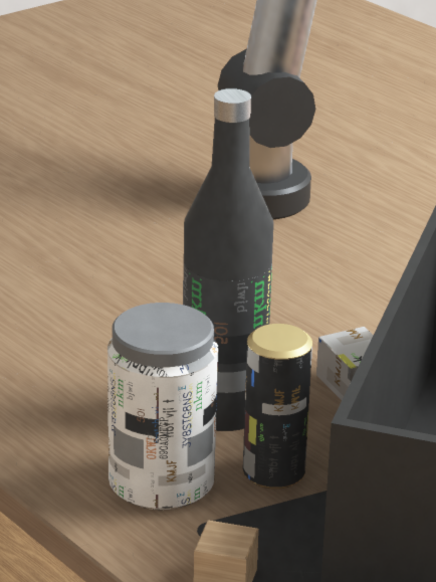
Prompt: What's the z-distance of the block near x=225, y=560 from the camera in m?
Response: 1.35 metres, roughly.

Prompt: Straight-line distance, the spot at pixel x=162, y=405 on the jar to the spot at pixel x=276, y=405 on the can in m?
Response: About 0.1 metres.

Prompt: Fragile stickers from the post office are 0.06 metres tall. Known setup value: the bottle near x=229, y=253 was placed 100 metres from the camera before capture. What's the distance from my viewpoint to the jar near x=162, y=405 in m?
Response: The camera is 1.41 metres from the jar near x=162, y=405.

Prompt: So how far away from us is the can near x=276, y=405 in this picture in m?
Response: About 1.45 metres.

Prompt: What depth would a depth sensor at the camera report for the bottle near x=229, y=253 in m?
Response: I think there's been a mix-up: it looks like 1.48 metres, not 100 metres.

